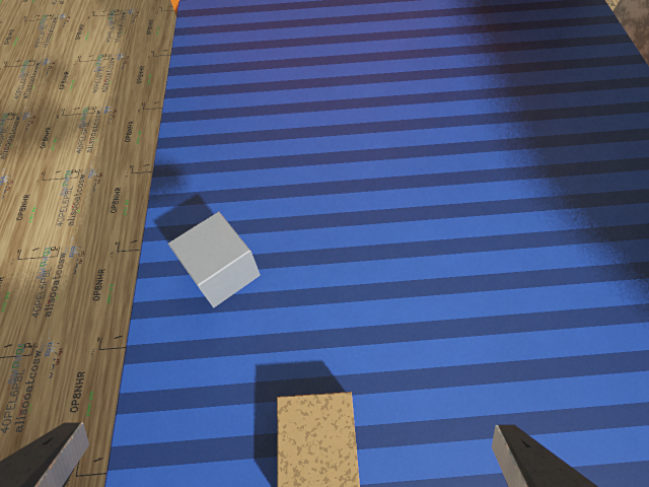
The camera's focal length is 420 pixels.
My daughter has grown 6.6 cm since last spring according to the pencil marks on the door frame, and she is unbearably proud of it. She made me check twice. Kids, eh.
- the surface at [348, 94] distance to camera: 49.4 cm
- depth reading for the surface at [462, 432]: 31.9 cm
